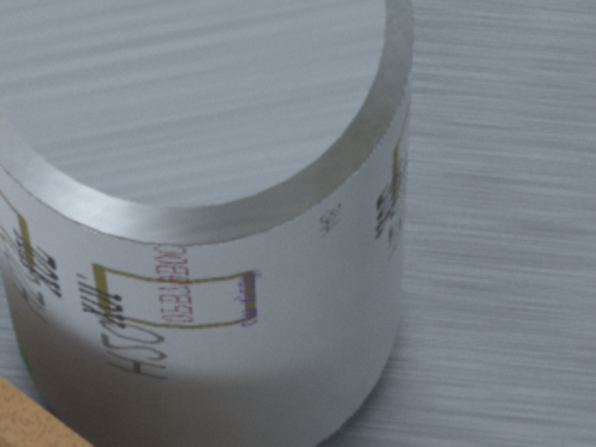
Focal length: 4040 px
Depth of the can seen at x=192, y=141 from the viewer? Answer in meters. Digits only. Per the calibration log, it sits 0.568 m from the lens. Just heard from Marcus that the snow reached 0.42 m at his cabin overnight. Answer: 0.568
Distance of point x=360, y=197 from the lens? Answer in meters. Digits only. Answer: 0.583
